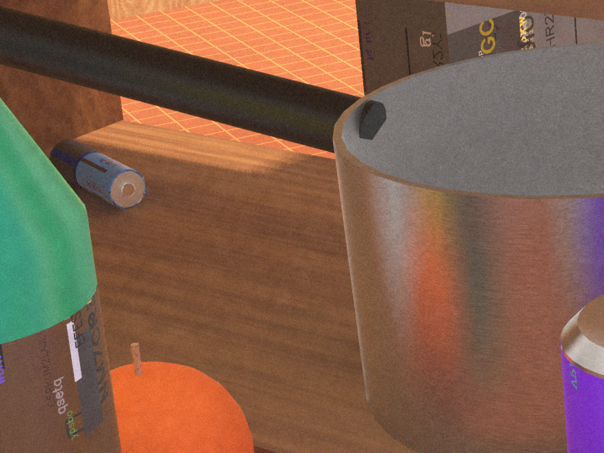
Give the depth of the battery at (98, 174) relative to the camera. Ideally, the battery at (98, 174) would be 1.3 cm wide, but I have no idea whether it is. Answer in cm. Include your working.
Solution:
Physical size: about 1.8 cm
Opposite edges: (88, 191), (106, 156)
Size in the image = sqrt((106 - 88)^2 + (191 - 156)^2) = 39 px
Focal length: about 2050 px
Depth = focal length * physical size / size in the image = 2050 * 1.8 / 39 = 94.6 cm
